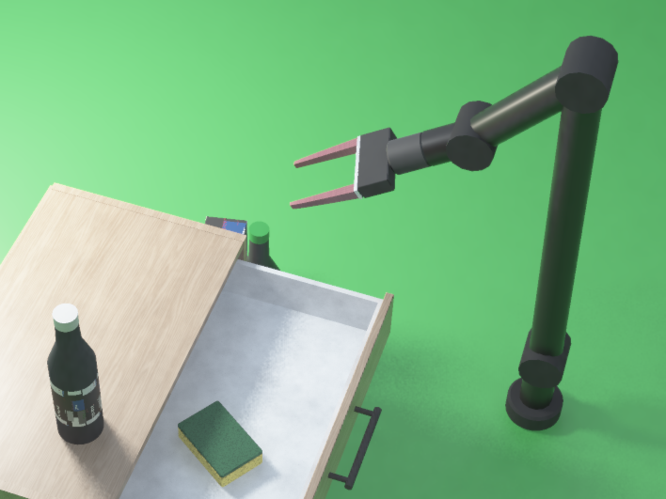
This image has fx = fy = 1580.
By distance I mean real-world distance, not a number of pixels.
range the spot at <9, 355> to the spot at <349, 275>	0.72m
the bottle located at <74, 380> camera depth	1.92m
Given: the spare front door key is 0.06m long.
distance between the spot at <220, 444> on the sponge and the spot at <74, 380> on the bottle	0.28m
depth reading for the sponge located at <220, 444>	2.12m
